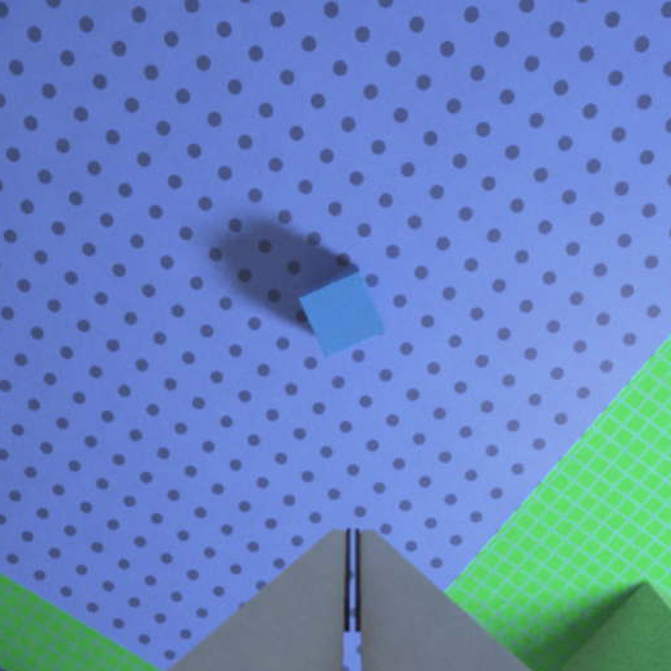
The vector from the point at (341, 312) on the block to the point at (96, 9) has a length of 12.7 inches.
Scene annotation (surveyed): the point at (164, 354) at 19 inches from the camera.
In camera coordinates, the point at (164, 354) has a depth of 19 inches.
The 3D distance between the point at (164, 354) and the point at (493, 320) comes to 12 inches.
